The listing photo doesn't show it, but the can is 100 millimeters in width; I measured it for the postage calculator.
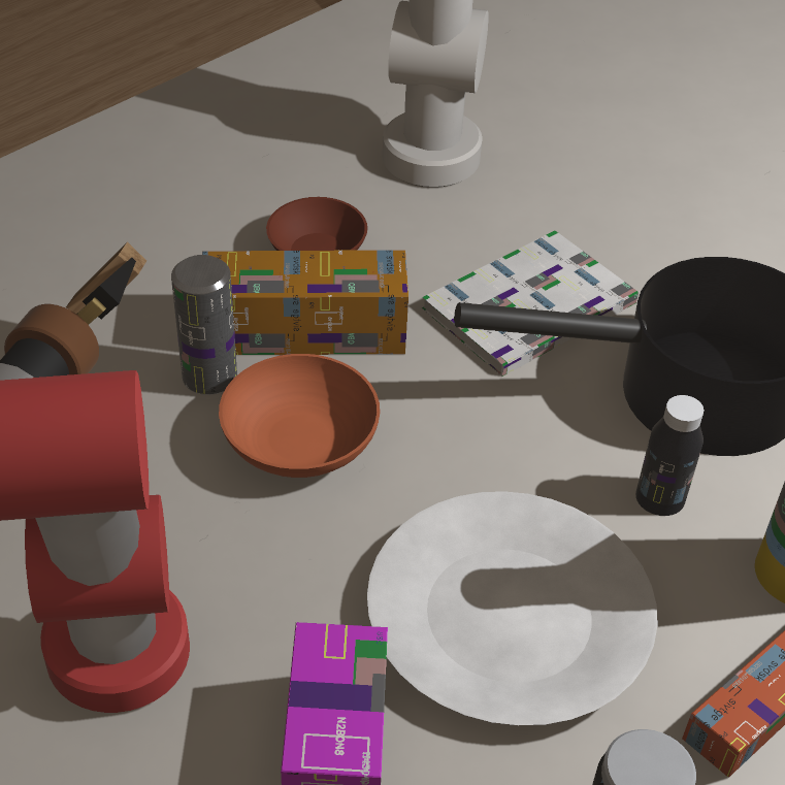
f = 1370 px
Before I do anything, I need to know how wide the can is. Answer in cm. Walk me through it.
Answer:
Real size = 10.0 cm (from the question)
So the width is 10.0 cm.
